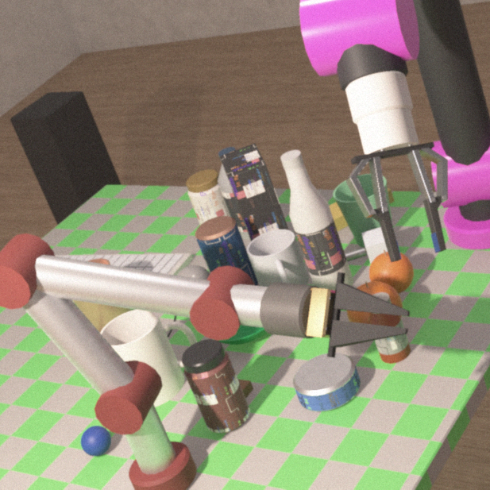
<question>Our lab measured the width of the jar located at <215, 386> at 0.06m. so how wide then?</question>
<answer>0.06m</answer>
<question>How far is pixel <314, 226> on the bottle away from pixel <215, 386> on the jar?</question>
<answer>about 0.32m</answer>
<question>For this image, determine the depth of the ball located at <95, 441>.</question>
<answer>about 1.54m</answer>
